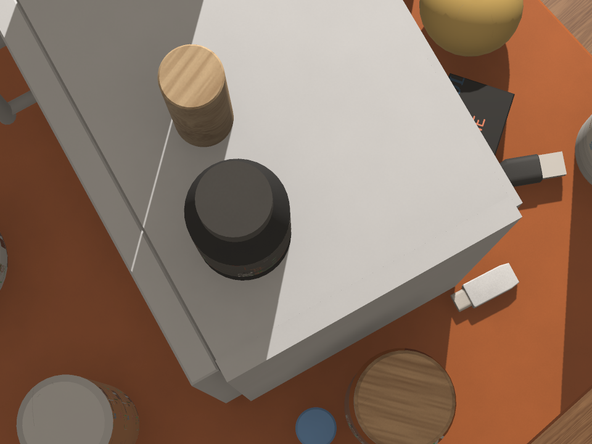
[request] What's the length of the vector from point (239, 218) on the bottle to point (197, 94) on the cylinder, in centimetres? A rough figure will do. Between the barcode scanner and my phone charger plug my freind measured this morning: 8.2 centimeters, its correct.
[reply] About 6 centimeters apart.
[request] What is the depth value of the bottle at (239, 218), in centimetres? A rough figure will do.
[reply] Its depth is about 55 centimeters.
